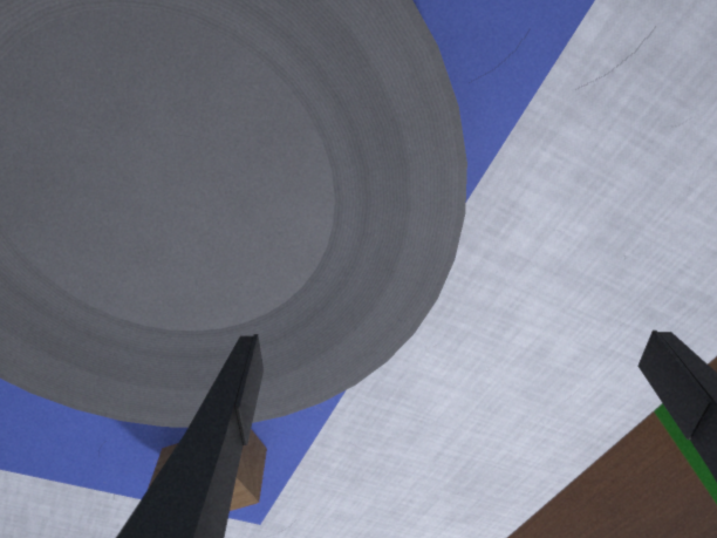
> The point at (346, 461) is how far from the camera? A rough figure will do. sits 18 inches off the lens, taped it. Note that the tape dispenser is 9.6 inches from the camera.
18 inches
